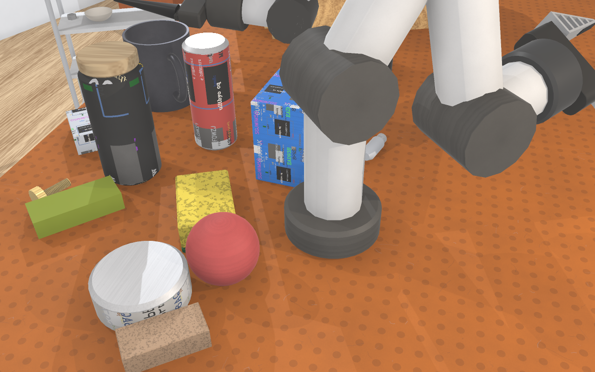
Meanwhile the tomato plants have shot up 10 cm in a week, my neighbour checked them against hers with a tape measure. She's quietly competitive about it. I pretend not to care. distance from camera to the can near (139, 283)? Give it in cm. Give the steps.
True size ≈ 8.2 cm
Endpoints: (91, 297), (187, 264)
Apparent size = sqrt((187 - 91)^2 + (297 - 264)^2) = 102 px
Focal length ≈ 560 px
Distance from the camera = focal length * true size / apparent size = 560 * 8.2 / 102 = 45.0 cm
